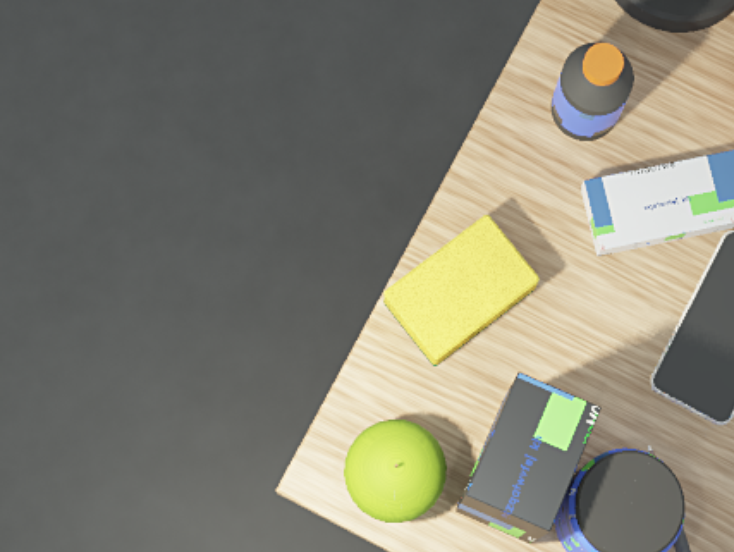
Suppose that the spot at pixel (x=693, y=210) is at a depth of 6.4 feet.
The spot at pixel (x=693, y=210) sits 6.4 feet from the camera.
